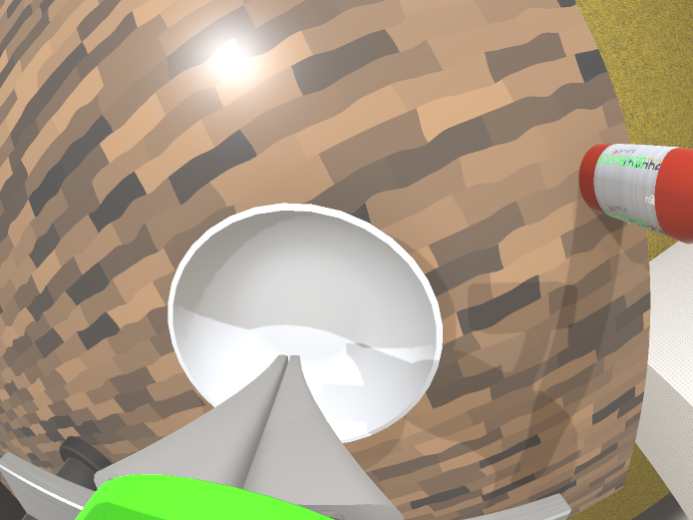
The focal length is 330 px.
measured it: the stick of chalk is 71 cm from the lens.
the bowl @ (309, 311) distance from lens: 18.3 cm
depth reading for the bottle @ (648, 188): 10.1 cm
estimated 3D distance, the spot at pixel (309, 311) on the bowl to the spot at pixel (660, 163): 19.4 cm
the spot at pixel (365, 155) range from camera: 16 cm
